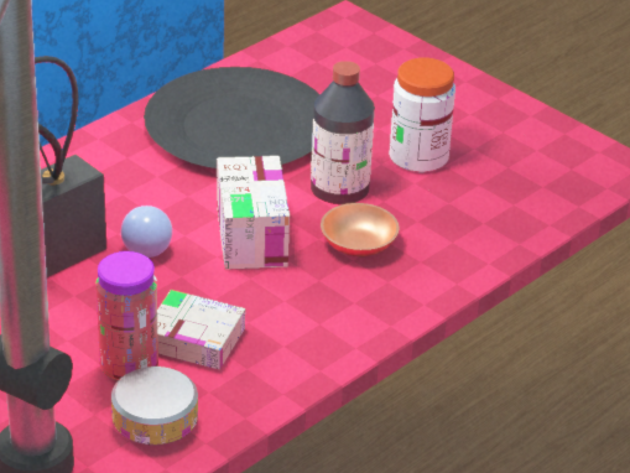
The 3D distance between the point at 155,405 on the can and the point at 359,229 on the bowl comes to 40 cm.
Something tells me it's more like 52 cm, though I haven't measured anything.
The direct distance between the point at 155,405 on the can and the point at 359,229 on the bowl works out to 40 cm.
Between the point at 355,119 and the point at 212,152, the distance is 21 cm.
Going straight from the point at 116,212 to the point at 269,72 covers 33 cm.
